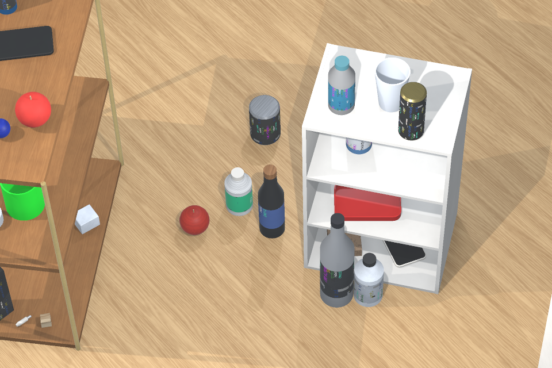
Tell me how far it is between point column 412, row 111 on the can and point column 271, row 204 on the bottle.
Approx. 0.59 meters.
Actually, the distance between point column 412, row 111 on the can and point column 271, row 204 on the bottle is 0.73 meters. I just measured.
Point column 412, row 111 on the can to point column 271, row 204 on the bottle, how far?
0.73 meters.
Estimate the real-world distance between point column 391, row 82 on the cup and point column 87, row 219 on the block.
Approx. 1.06 meters.
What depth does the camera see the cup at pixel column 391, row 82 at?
Approx. 4.69 meters.
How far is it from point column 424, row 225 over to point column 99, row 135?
Approx. 1.08 meters.
